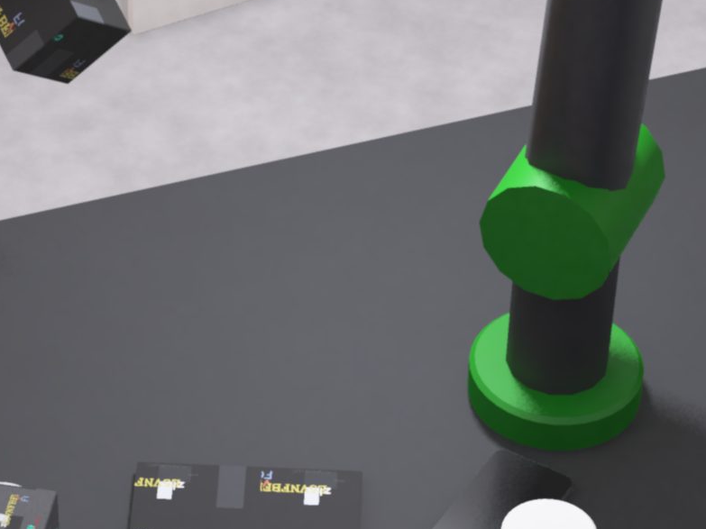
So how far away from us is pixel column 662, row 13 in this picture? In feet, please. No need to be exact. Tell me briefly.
13 ft from the camera.
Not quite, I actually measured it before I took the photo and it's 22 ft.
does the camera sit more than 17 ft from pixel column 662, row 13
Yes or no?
Yes
